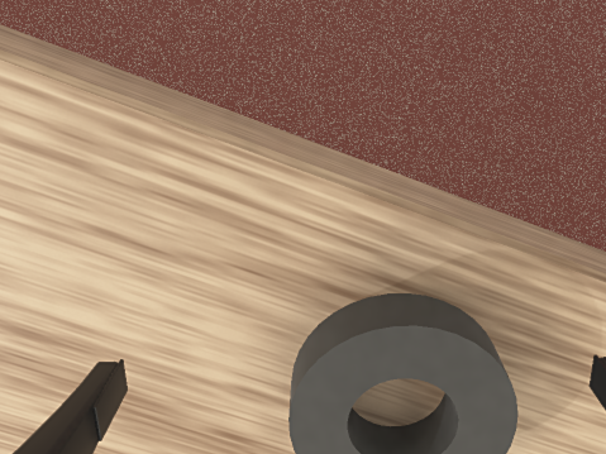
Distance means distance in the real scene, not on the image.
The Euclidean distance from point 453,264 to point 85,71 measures 116 millimetres.
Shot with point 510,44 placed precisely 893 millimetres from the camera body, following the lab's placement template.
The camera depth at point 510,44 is 893 millimetres.
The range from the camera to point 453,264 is 184 millimetres.
